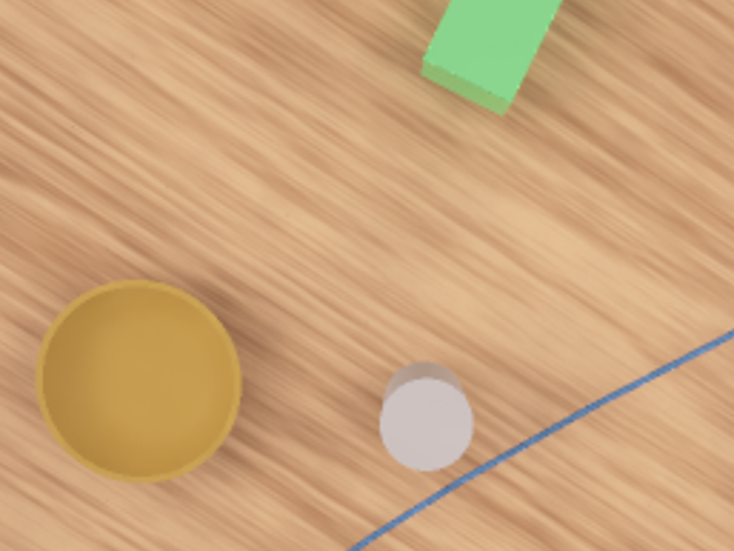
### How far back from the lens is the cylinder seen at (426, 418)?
The camera is 33.8 centimeters from the cylinder seen at (426, 418).

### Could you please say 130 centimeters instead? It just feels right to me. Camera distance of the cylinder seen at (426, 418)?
33.8 centimeters from the camera.

